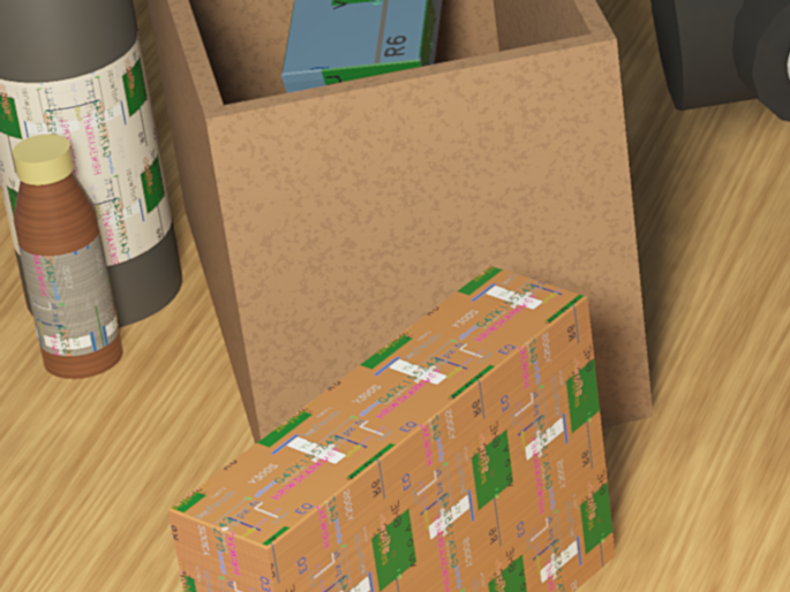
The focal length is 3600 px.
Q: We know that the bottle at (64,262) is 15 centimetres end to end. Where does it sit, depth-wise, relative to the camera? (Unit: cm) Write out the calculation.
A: Real size = 15.0 cm, as given
Opposite edges: (38, 135), (86, 376)
Size in the image = √((86 - 38)² + (376 - 135)²) = 246 px
Distance from the camera = focal length · real size / size in the image = 3600 · 15.0 / 246 = 219.5 cm
